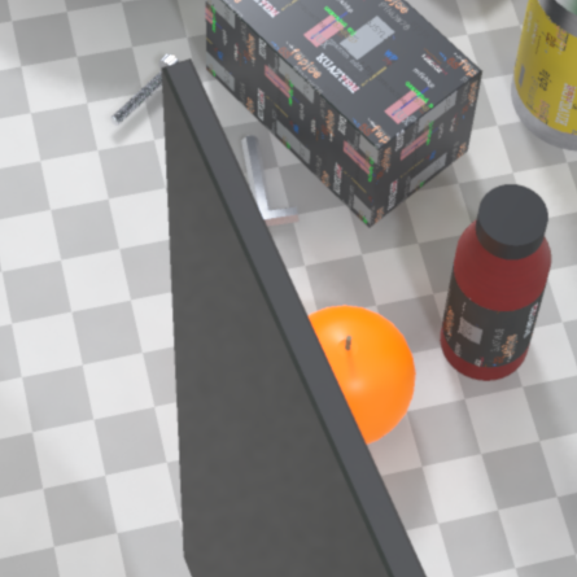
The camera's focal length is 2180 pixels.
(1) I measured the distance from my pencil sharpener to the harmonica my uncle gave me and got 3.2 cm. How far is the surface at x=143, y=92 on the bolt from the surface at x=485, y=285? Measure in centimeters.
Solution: ~22.8 centimetres
